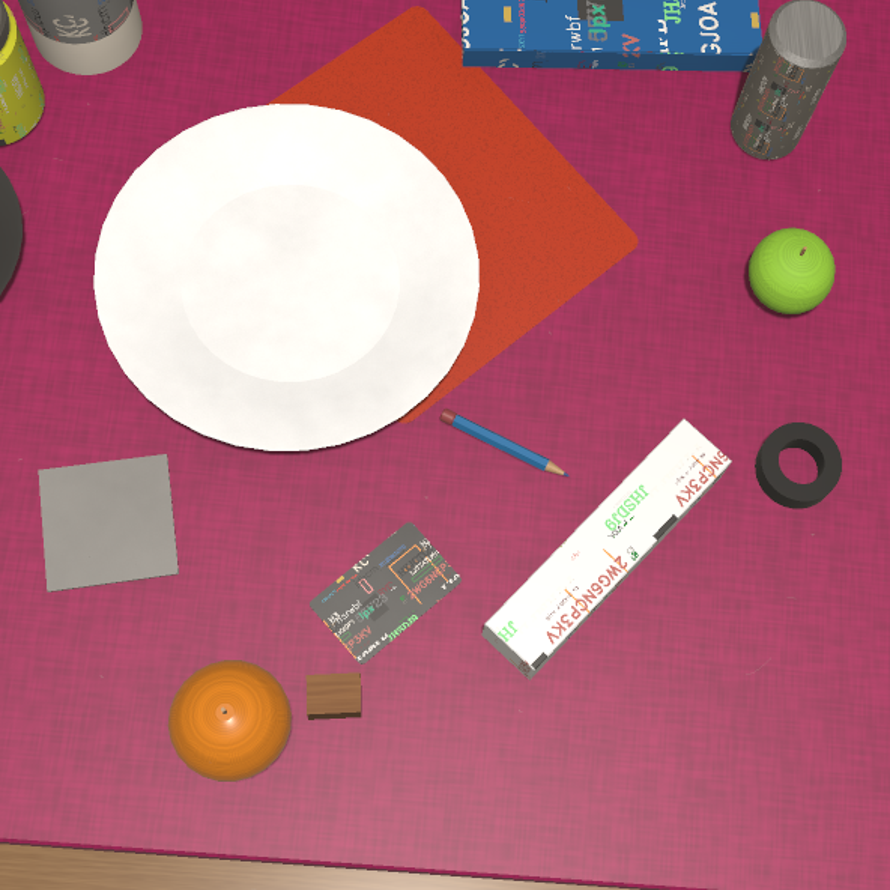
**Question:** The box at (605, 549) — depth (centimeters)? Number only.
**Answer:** 100.8

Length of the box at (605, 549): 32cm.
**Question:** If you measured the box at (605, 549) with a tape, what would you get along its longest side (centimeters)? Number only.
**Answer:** 32

